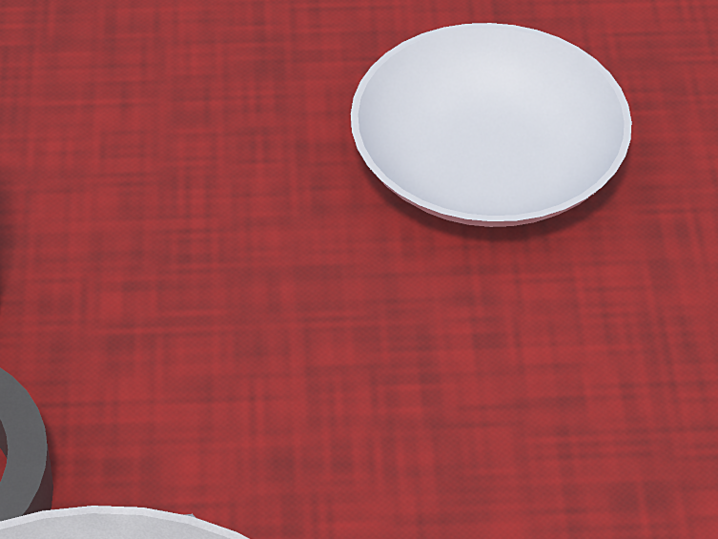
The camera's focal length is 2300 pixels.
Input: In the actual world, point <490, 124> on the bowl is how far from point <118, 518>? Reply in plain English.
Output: roughly 0.289 meters
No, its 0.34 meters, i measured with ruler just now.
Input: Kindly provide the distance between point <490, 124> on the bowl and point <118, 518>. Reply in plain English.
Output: Straight line: 0.34 meters.
